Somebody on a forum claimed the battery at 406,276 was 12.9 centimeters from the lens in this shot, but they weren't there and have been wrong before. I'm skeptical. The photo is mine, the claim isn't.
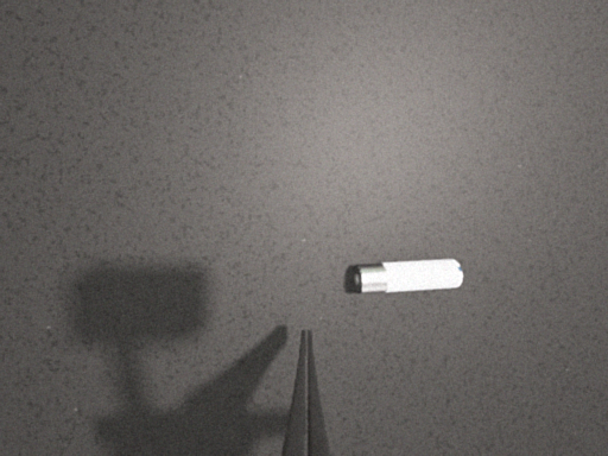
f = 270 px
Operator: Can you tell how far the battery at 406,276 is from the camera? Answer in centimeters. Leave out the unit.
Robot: 16.5
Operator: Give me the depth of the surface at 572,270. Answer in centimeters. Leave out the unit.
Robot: 20
